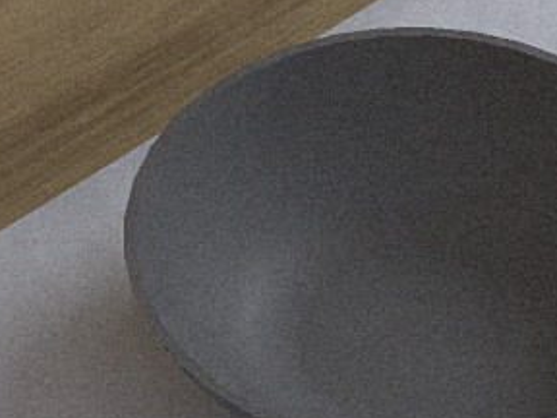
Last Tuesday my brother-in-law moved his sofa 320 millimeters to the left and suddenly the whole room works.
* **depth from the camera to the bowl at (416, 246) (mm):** 957
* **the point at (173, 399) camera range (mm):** 928
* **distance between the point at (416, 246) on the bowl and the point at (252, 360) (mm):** 57
